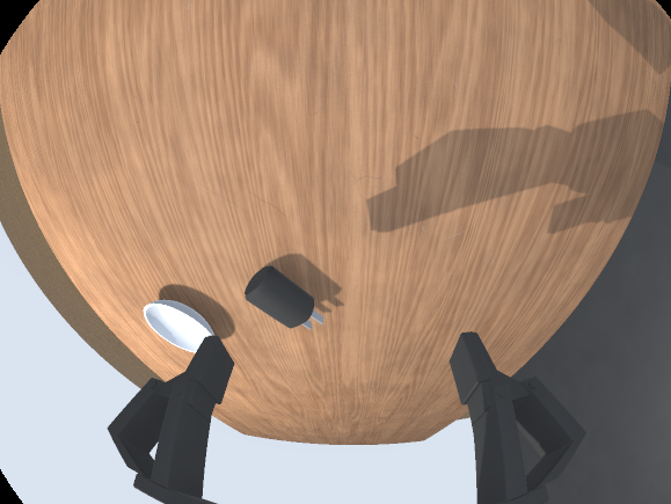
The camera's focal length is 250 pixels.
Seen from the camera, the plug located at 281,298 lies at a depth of 15.6 cm.
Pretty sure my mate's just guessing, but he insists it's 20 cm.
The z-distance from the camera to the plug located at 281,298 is 15.6 cm.
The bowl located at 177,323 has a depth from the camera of 22.3 cm.
